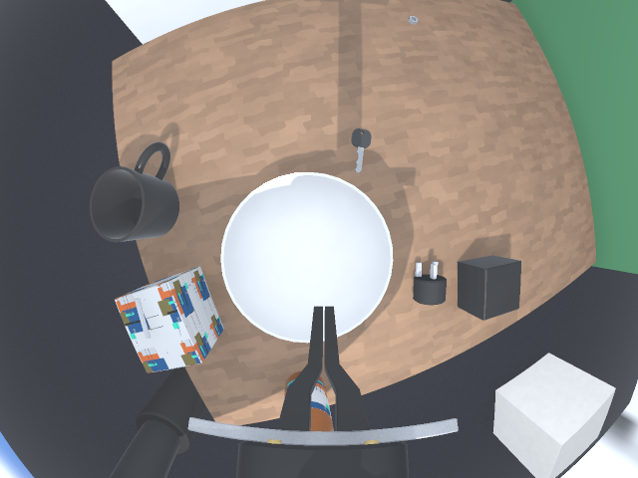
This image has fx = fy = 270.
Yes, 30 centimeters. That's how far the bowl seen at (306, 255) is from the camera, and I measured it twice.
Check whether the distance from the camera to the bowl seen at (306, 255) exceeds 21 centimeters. yes
